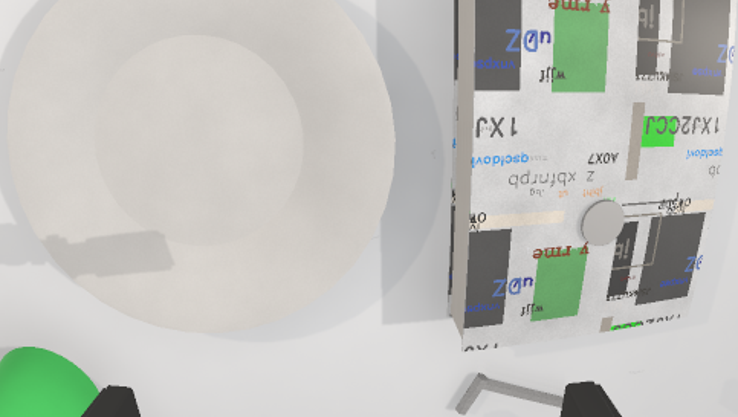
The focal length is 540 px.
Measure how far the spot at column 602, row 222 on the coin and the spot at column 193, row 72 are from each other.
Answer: 17.2 centimetres.
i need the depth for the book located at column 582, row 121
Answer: 19.1 centimetres.
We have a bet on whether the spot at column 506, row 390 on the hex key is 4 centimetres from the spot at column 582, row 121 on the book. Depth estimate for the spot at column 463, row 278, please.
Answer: 22 centimetres.
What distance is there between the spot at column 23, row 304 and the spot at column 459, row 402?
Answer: 22.9 centimetres.
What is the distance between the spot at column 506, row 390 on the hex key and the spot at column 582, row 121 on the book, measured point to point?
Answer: 14.7 centimetres.
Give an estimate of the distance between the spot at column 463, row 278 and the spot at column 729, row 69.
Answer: 14.7 centimetres.
